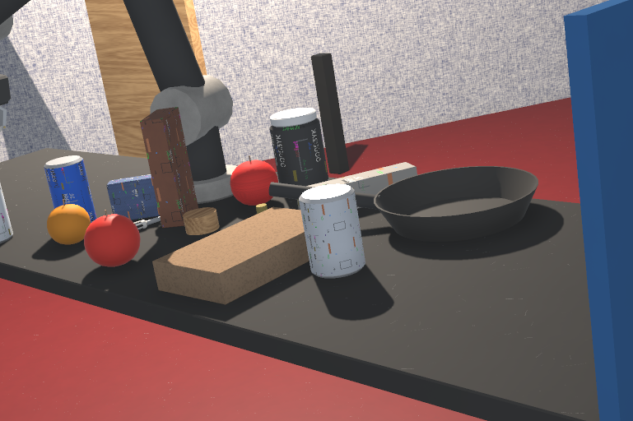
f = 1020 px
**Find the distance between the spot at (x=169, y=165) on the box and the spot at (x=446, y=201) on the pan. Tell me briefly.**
Roughly 1.5 feet in a straight line.

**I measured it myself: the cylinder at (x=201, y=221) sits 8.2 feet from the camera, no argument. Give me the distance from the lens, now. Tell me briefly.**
The camera is 8.2 feet from the cylinder at (x=201, y=221).

